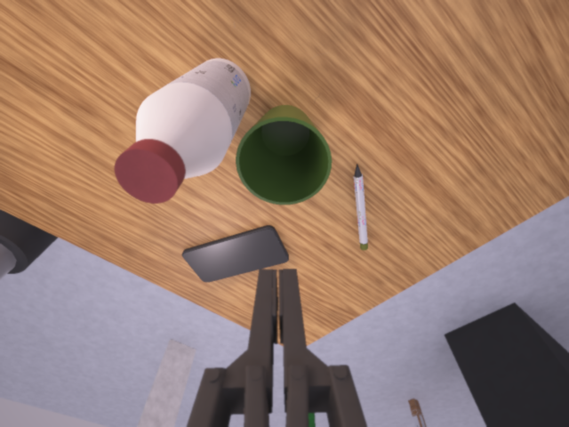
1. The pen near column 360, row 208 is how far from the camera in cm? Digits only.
35
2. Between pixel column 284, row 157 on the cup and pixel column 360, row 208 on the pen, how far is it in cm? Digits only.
12
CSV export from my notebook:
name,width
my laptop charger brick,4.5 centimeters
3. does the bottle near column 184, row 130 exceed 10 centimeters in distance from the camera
yep
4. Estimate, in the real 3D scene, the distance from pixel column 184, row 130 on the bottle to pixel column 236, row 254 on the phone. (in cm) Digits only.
27
